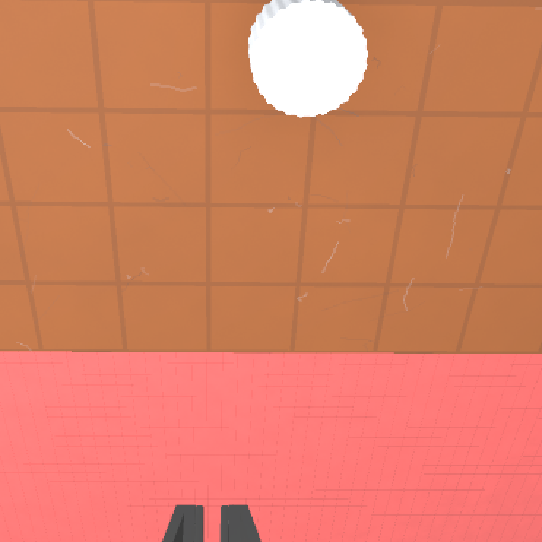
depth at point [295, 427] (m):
1.377
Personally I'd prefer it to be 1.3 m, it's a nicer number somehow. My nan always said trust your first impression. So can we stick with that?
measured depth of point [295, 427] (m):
1.377
